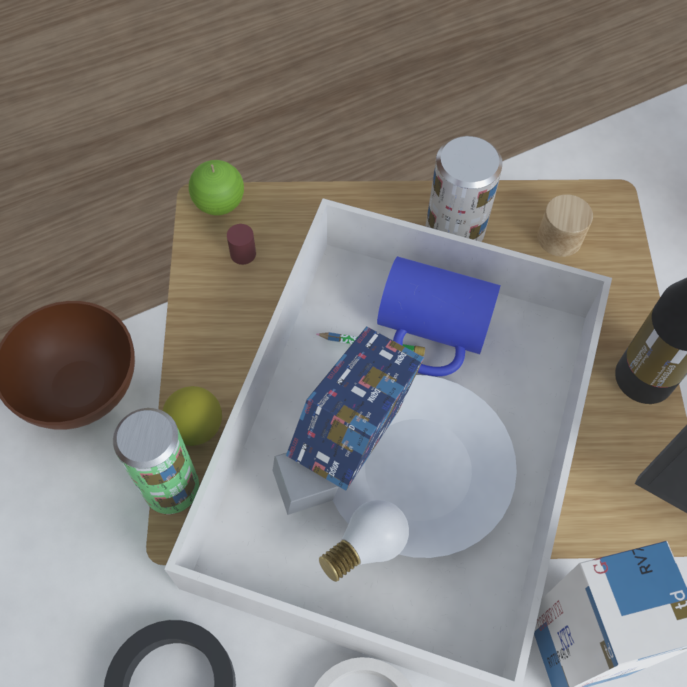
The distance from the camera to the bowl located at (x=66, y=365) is 88 cm.
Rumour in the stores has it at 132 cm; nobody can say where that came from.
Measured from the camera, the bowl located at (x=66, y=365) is 88 cm away.
